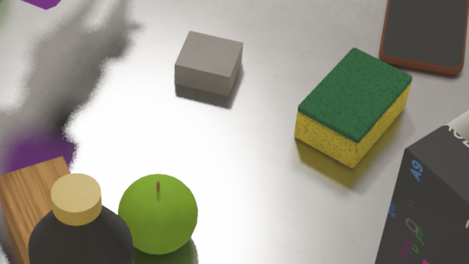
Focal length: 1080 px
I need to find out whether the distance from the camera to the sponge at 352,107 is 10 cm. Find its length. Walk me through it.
Distance ≈ 90.8 cm
Opposite edges: (316, 148), (387, 63)
Apparent size = √((387 − 316)² + (148 − 63)²) = 111 px
True size = distance × apparent size / focal length = 90.8 × 111 / 1080 = 9.3 cm
